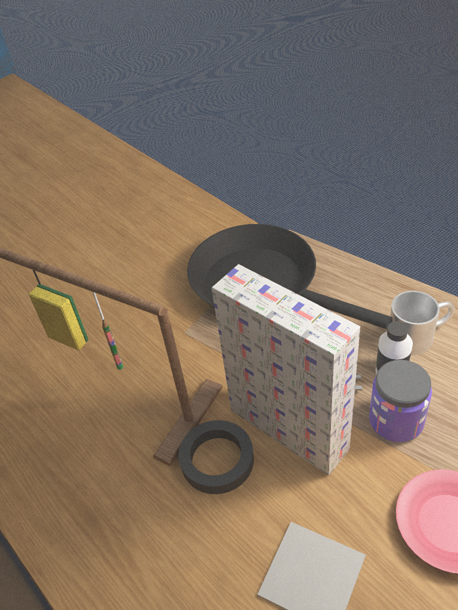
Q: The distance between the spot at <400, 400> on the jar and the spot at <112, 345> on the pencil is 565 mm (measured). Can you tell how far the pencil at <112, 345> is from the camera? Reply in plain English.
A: In camera coordinates, the pencil at <112, 345> has a depth of 1256 mm.
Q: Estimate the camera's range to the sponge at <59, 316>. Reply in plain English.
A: The range from the camera to the sponge at <59, 316> is 1220 mm.
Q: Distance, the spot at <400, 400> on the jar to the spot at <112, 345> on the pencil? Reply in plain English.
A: Taking depth into account, the spot at <400, 400> on the jar and the spot at <112, 345> on the pencil are 565 mm apart.
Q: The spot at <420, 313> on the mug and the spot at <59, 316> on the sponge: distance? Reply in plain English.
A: Taking depth into account, the spot at <420, 313> on the mug and the spot at <59, 316> on the sponge are 789 mm apart.
